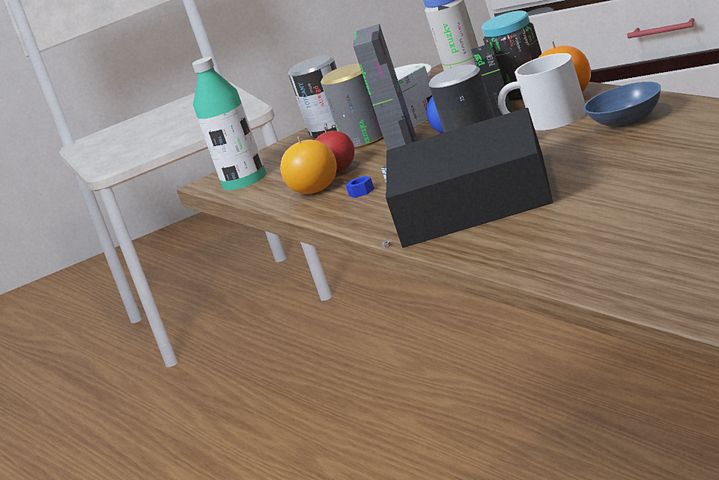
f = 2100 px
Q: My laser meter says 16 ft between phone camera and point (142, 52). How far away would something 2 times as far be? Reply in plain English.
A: Going by the figure you gave, it's 32 ft.
